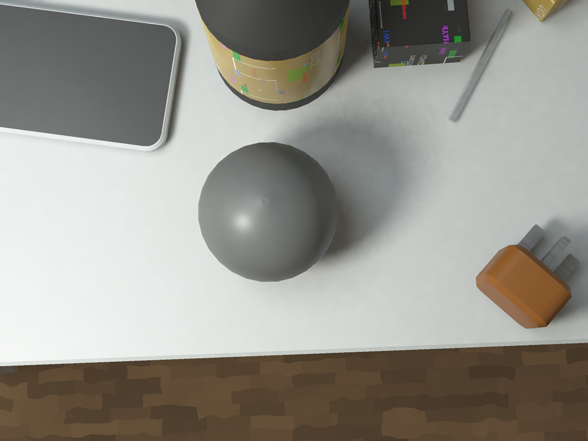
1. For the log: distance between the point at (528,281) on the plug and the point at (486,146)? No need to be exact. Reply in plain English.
roughly 8 centimeters
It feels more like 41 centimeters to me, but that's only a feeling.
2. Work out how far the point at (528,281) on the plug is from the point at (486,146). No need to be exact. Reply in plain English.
Somewhere around 8 centimeters.
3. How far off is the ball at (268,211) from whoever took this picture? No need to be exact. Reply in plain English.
Around 44 centimeters.
